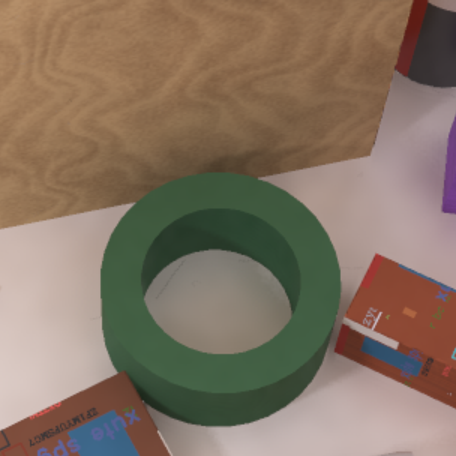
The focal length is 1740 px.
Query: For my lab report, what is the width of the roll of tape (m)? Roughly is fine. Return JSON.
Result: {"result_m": 0.11}
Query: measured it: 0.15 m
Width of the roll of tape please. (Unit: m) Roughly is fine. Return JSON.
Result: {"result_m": 0.15}
